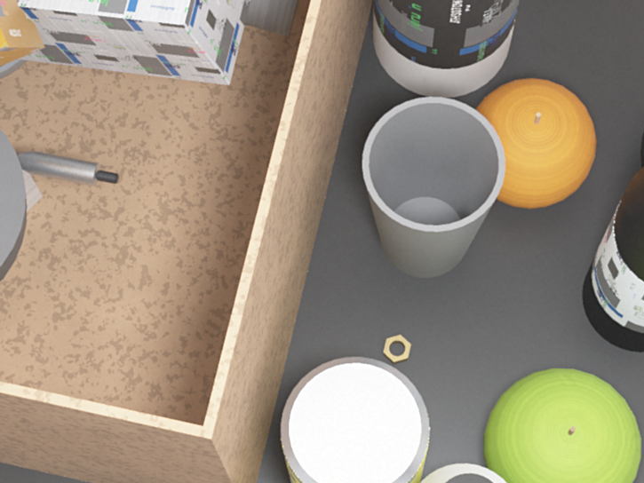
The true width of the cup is 65 mm.
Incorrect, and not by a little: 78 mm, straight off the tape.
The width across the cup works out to 78 mm.
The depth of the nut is 1047 mm.
